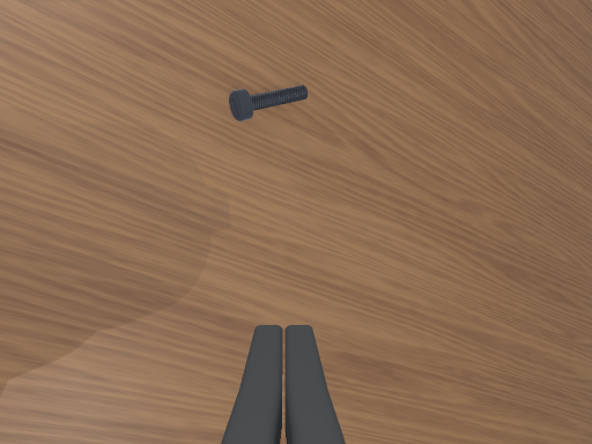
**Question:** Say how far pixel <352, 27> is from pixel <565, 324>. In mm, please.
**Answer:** about 275mm

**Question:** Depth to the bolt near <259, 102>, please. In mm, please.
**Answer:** about 222mm

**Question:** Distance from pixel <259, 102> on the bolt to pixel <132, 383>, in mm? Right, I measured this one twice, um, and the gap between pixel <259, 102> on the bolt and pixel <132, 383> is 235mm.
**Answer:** 235mm

